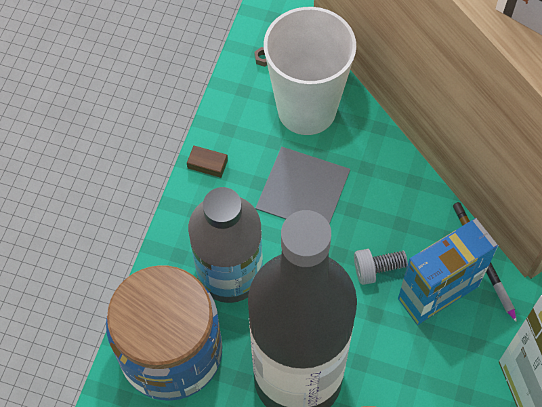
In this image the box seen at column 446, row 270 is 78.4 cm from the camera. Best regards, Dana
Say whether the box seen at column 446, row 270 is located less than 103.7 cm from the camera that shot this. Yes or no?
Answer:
Yes
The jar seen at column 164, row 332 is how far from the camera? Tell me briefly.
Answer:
The jar seen at column 164, row 332 is at a depth of 76 cm.
